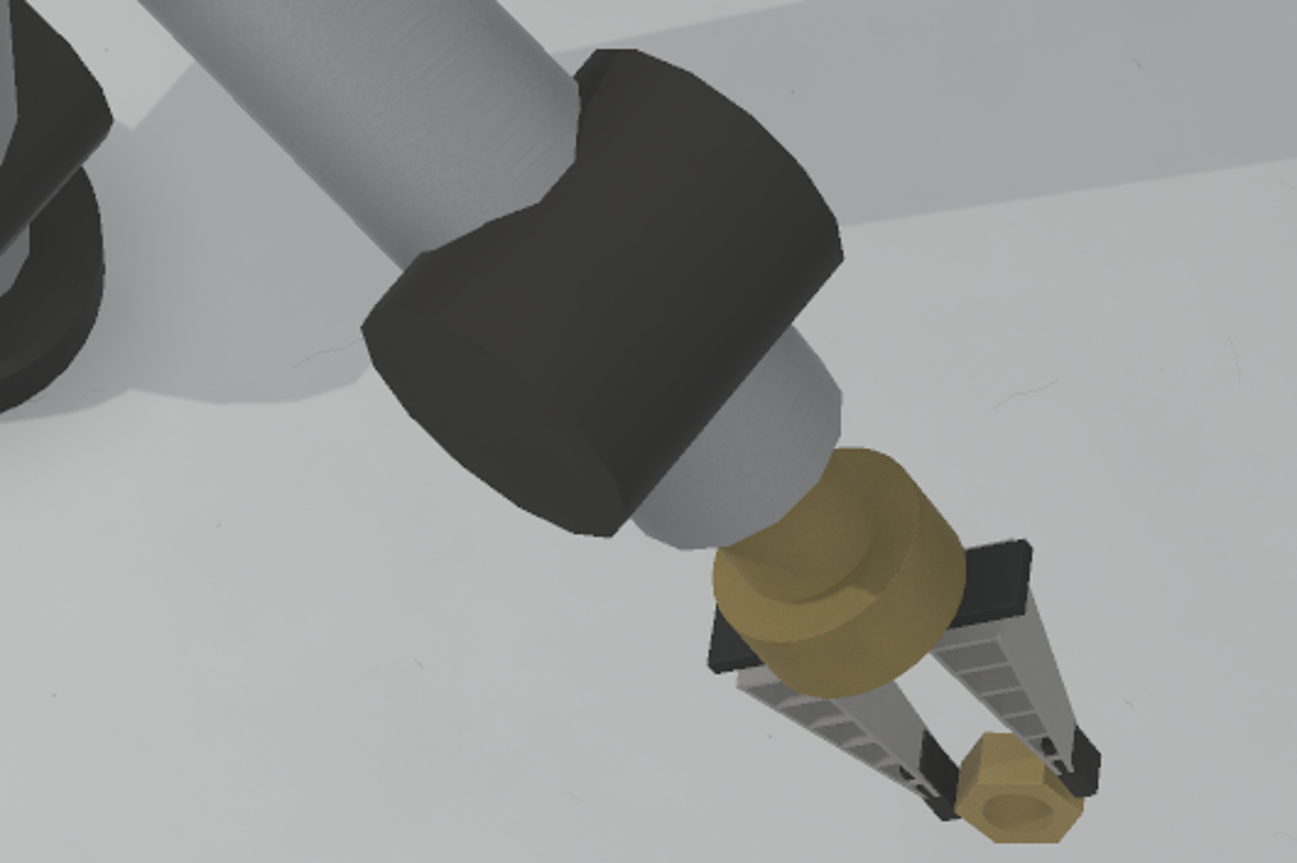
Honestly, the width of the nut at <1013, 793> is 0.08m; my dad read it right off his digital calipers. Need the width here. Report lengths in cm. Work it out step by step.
Real span = 8.0 cm (given)
No estimate is needed, so the answer is 8.0 cm.
